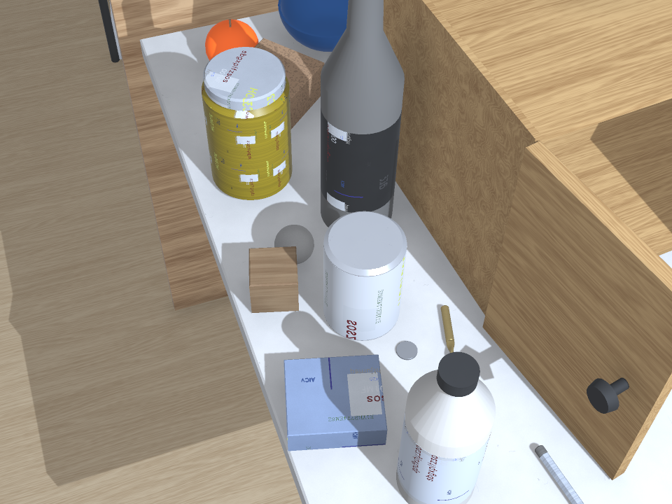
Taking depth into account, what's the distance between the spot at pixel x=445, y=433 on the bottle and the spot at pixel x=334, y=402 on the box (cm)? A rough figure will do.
16
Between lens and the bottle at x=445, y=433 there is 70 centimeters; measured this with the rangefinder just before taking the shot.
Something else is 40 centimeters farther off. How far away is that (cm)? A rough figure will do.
110
